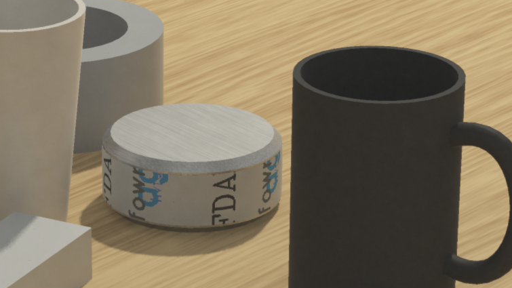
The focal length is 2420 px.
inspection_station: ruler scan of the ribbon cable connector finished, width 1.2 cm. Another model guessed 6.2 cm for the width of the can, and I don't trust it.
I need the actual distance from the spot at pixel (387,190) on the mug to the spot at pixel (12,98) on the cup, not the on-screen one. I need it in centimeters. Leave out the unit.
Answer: 18
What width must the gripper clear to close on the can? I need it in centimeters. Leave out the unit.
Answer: 8.3
